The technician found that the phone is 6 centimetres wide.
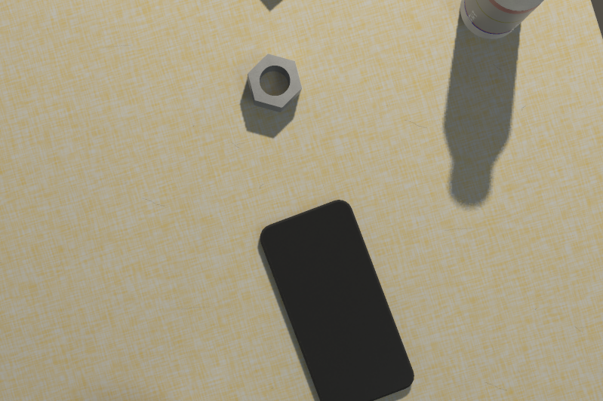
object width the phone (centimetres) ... 6
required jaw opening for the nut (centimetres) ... 3
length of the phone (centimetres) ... 12
